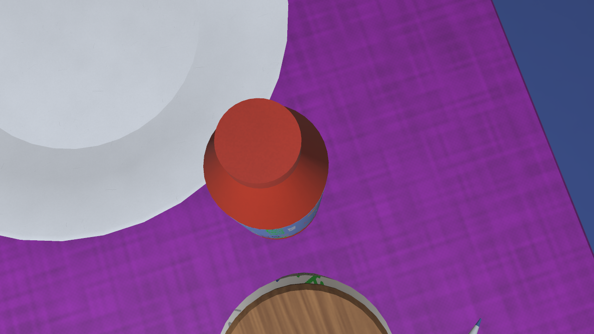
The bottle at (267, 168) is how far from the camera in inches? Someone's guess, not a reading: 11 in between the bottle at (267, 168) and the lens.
It's 8 in away.
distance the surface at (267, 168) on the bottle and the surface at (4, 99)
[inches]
~9 in
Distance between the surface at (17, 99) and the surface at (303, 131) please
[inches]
Just about 9 in.
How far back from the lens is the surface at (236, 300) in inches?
The depth is 14 in.
